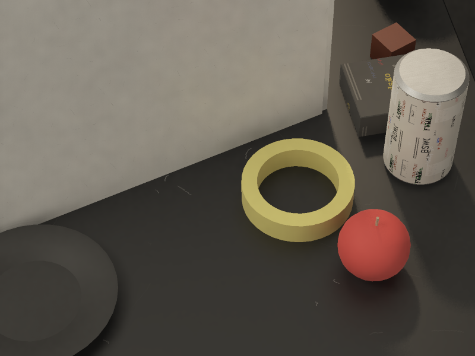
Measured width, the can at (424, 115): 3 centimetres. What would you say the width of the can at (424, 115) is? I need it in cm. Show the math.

Actual span ≈ 3.0 cm (from the question)
Answer: 3.0 cm
